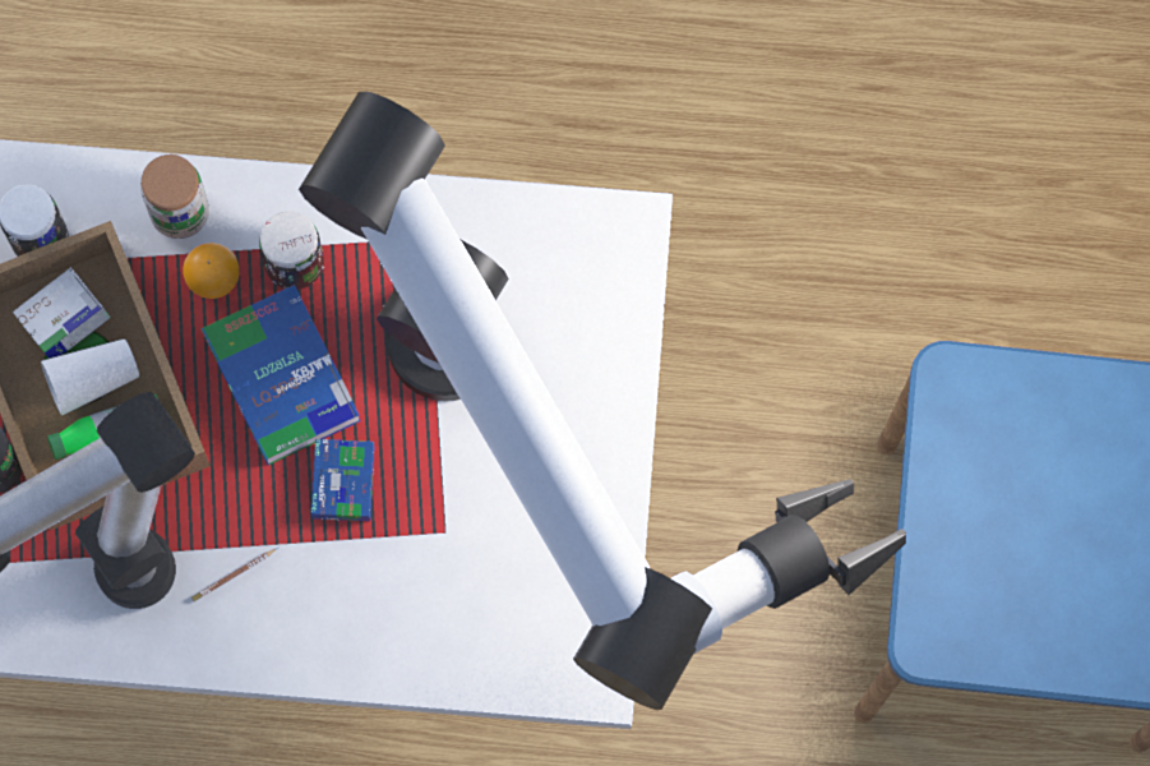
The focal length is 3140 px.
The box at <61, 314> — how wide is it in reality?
0.3 ft

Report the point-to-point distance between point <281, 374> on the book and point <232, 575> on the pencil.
0.8 ft

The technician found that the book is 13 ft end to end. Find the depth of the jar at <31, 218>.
11.9 ft

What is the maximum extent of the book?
It looks closer to 0.6 ft, so I'd double-check that 13 ft.

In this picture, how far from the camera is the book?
12 ft

